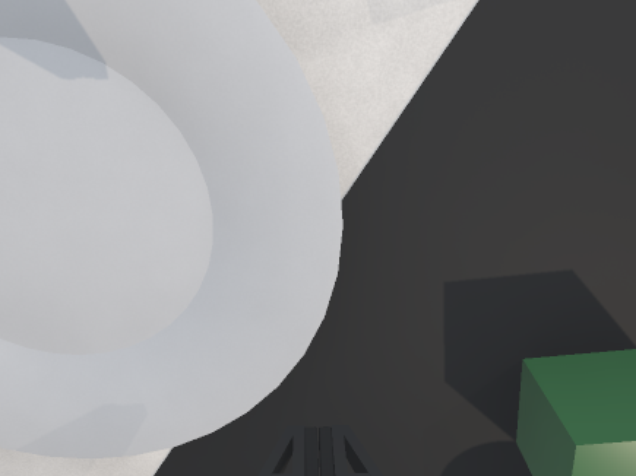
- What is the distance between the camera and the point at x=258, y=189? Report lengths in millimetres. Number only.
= 151
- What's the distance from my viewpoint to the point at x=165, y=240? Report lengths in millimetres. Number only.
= 164
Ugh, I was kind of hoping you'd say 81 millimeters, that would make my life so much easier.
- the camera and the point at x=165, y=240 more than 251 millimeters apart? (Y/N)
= N
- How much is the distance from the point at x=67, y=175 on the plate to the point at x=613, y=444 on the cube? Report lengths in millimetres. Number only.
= 183
